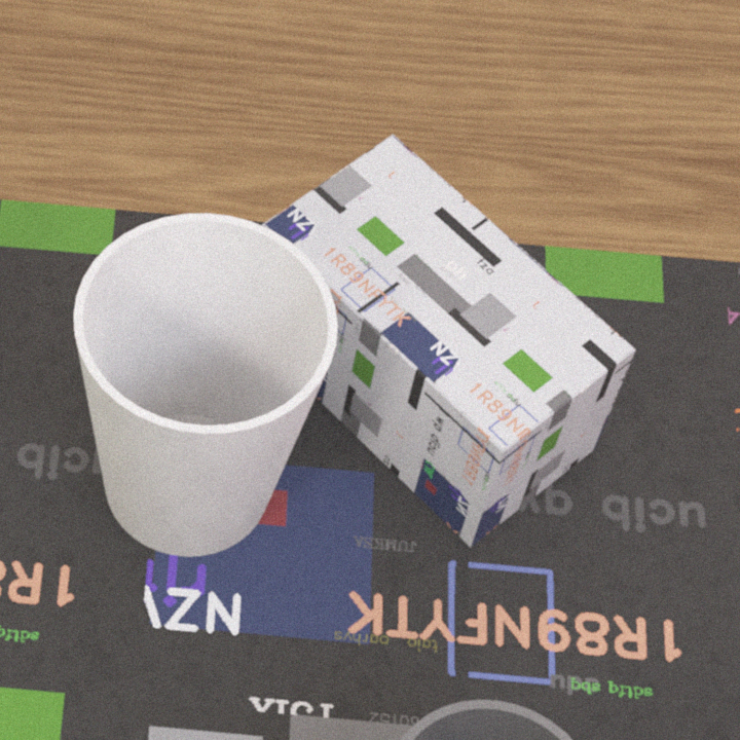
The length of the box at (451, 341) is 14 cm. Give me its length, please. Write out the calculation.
True size ~ 14.0 cm (as stated)
There's nothing to calculate: the length is 14.0 cm.
